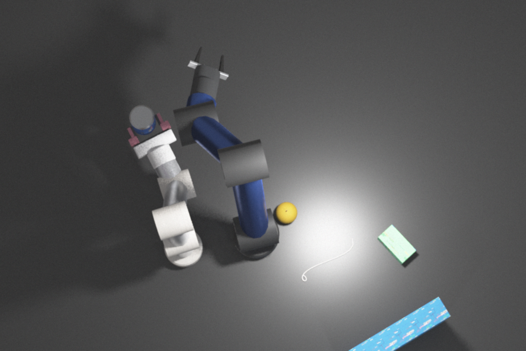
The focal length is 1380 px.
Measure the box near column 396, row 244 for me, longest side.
That's around 0.1 m.
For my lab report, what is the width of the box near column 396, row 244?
Around 0.06 m, I'd say.
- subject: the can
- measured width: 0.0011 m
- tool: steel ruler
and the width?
Roughly 0.06 m. The 0.0011 m figure must have the wrong number or unit.
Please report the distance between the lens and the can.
Somewhere near 3.65 m.
